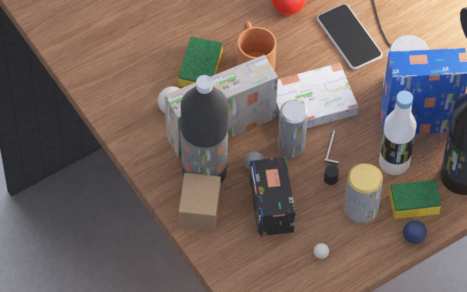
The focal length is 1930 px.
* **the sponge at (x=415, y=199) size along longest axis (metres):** 0.09
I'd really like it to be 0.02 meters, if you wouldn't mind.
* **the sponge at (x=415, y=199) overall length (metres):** 0.09
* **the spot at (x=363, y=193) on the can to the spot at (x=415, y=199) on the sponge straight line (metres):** 0.14
